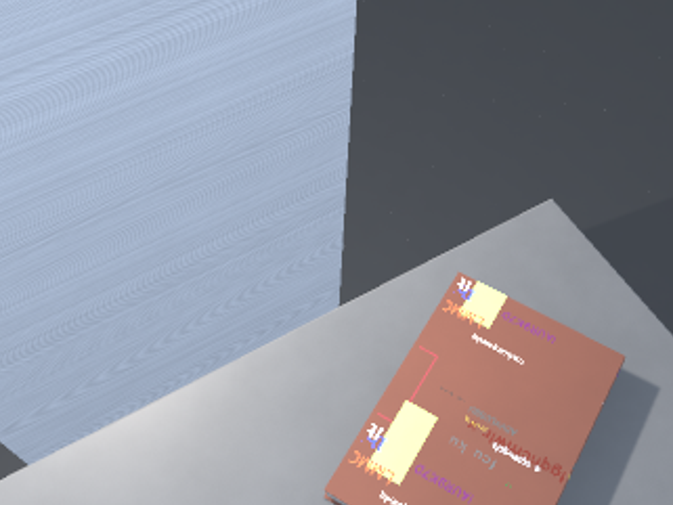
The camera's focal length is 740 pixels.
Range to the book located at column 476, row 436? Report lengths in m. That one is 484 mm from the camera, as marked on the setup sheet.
0.484

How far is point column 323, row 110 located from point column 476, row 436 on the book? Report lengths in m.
0.528

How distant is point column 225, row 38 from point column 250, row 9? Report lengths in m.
0.037

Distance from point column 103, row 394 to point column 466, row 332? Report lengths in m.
0.798

